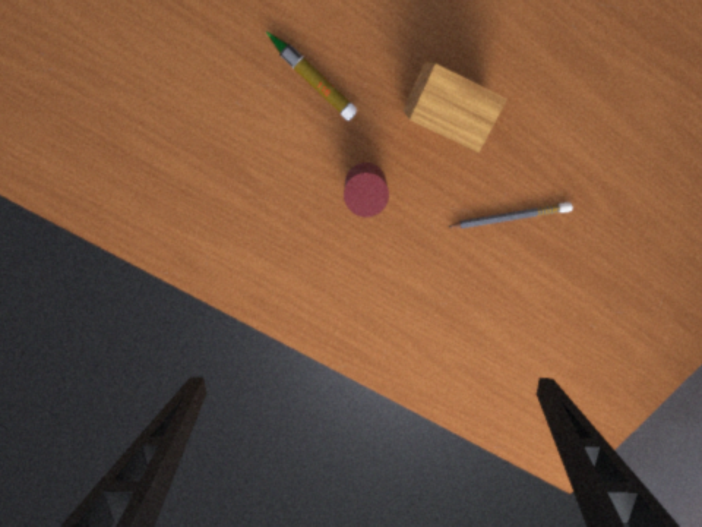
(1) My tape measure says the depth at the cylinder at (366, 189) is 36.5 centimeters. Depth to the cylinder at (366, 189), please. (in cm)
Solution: 36.5
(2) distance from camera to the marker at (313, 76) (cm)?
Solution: 36.4
